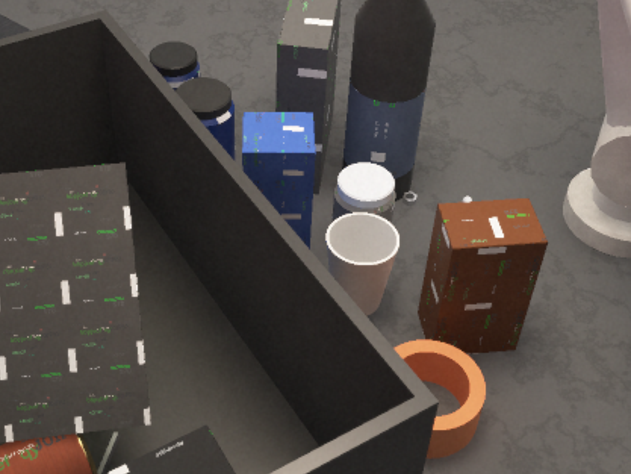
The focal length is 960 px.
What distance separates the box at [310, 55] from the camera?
1.037 metres
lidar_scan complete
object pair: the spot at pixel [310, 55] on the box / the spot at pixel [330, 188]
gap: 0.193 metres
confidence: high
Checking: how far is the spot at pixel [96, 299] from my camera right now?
0.776 metres
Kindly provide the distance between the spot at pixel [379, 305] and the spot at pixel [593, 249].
0.26 metres
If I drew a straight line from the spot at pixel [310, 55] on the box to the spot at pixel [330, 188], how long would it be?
0.193 metres
